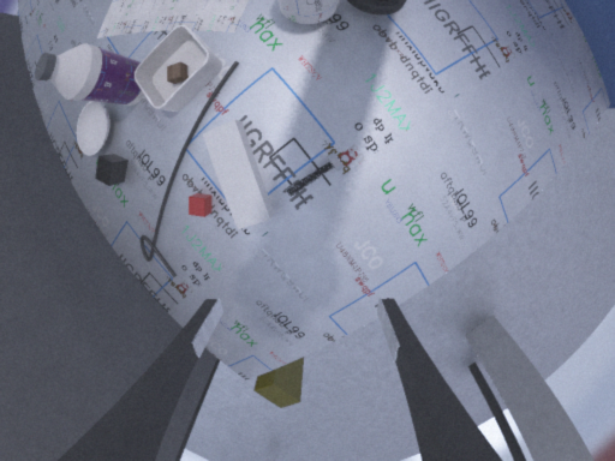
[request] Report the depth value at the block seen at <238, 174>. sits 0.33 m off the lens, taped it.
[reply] 0.33 m
